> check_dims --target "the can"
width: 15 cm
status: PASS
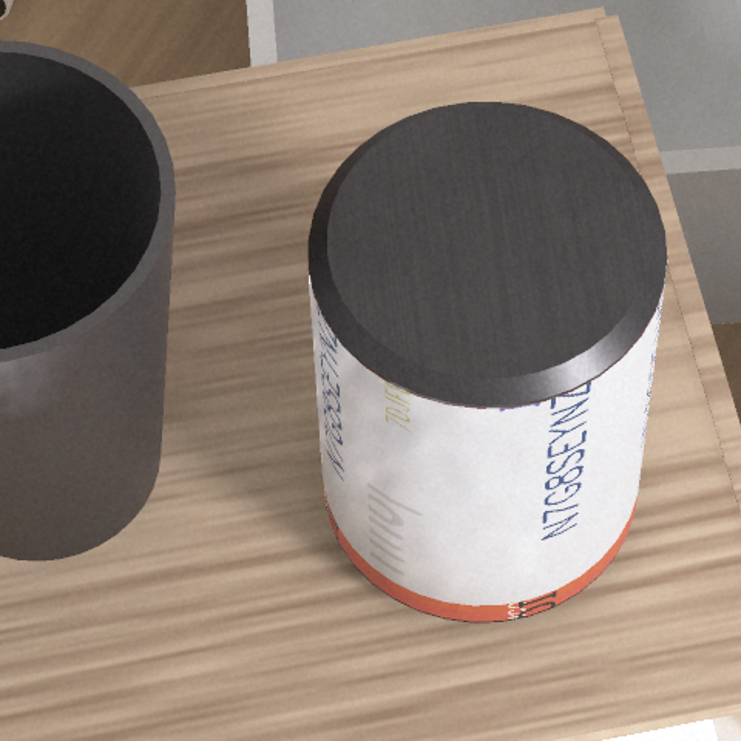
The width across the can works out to 15 cm.
